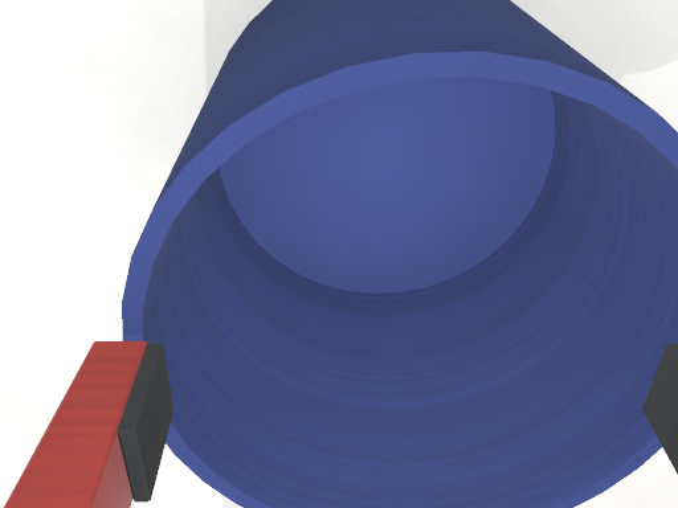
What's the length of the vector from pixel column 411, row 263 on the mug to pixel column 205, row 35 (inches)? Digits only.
3.2
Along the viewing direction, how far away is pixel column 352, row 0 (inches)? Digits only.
4.3
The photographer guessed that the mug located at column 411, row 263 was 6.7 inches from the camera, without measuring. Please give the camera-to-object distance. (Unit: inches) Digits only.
7.3
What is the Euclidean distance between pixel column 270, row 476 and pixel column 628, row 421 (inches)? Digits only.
2.6
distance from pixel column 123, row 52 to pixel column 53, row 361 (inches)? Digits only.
4
